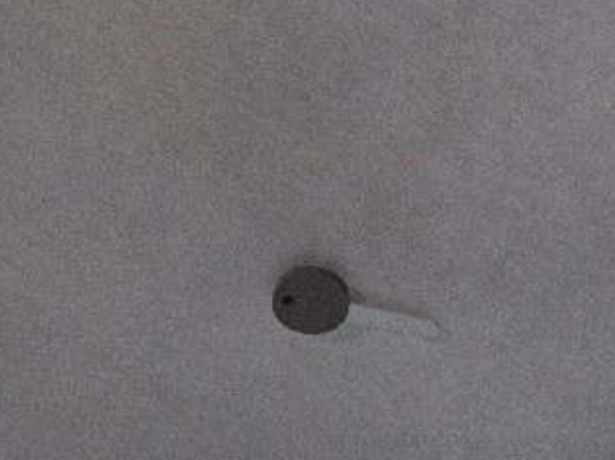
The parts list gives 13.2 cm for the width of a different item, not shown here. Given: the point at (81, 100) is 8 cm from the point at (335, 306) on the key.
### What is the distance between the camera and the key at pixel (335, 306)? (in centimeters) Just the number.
14

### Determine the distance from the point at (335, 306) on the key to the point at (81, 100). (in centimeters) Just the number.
8

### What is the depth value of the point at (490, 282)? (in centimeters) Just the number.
13.7

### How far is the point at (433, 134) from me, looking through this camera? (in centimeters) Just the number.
11.8

